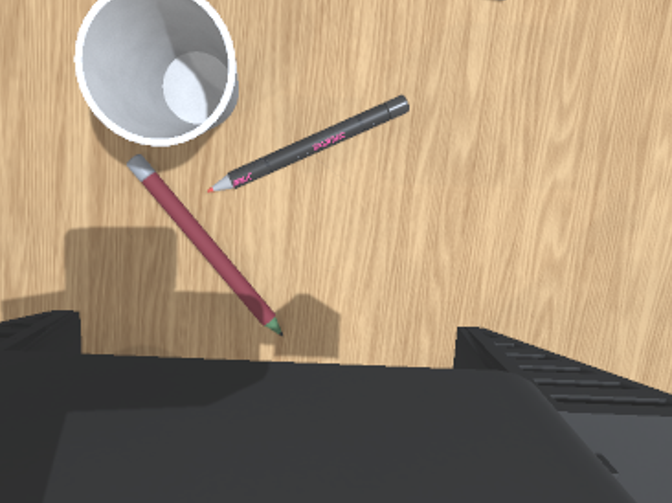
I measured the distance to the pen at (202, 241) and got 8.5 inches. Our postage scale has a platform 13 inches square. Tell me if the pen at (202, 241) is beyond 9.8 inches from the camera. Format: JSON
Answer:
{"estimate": false}
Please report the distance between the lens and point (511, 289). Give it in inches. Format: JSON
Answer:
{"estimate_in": 9.3}
